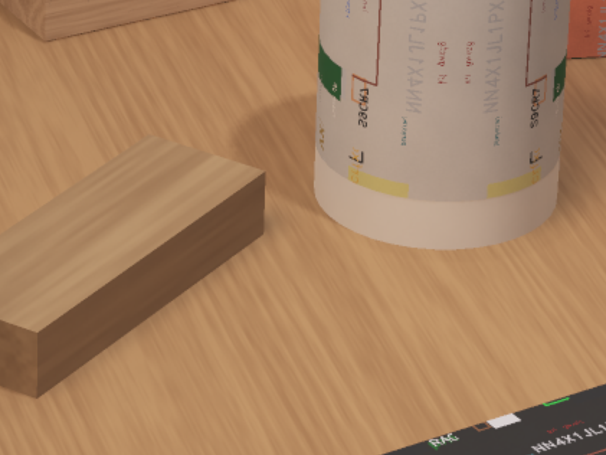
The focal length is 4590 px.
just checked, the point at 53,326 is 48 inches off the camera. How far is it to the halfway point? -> 24 inches
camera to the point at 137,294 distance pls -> ~49.4 inches
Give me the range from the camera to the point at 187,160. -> ~51.3 inches
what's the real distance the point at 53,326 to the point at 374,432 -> ~3.5 inches
